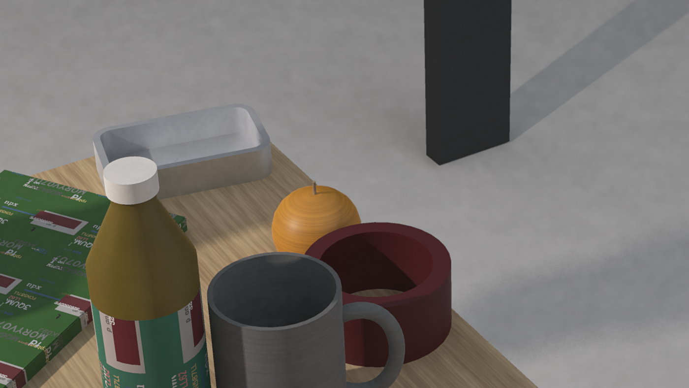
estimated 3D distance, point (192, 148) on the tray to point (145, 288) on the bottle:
41 centimetres
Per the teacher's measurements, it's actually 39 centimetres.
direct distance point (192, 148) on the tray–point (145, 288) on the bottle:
39 centimetres
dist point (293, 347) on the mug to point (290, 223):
19 centimetres
